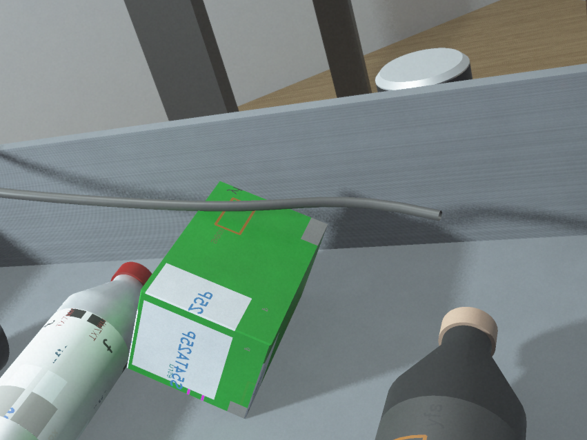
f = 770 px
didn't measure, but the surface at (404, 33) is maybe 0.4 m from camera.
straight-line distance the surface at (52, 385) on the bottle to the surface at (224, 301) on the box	0.116 m
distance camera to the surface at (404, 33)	3.886 m
